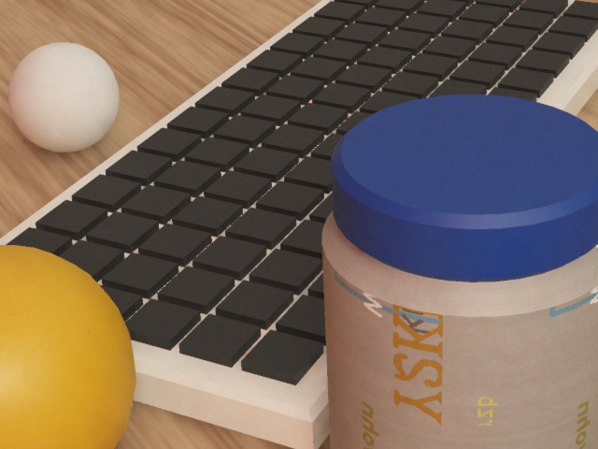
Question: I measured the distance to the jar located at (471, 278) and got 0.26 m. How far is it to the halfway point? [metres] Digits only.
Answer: 0.13

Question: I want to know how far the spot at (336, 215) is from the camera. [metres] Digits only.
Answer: 0.279

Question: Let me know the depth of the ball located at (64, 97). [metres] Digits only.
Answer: 0.476

